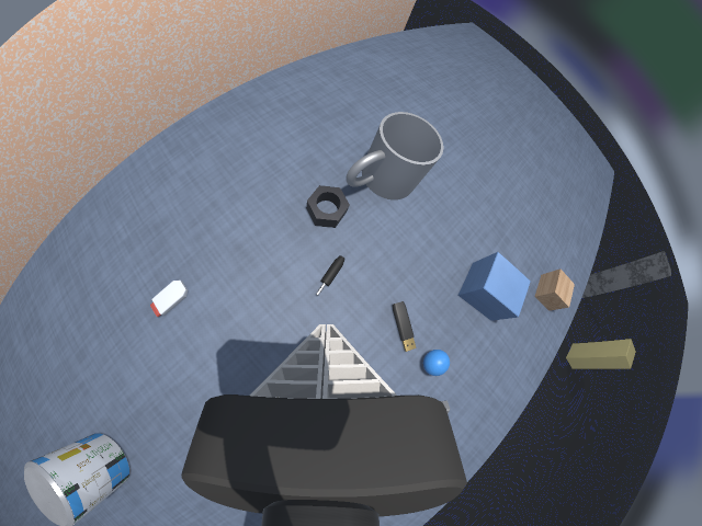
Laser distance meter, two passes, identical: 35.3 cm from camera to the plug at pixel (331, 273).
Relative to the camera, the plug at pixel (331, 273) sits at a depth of 35.3 cm.
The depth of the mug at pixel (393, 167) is 33.7 cm.
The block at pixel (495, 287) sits 33.7 cm from the camera.
